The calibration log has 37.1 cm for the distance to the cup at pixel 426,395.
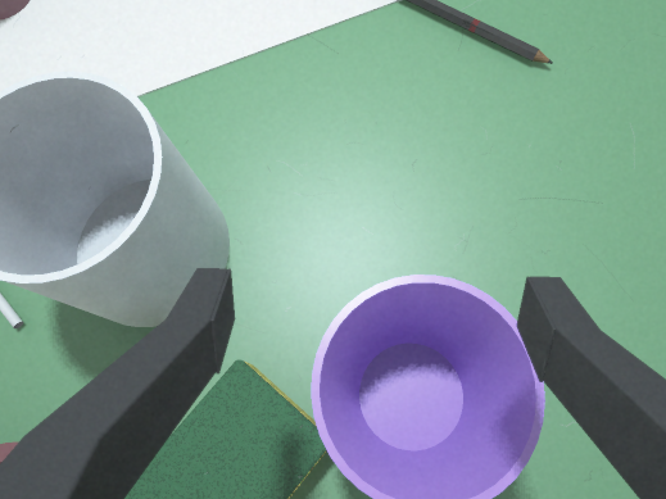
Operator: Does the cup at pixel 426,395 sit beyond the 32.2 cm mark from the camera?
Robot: Yes.
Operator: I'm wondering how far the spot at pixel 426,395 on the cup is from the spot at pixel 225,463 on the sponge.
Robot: It comes to 13.1 cm.
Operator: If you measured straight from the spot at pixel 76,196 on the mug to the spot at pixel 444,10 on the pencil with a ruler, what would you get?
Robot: Straight line: 30.9 cm.
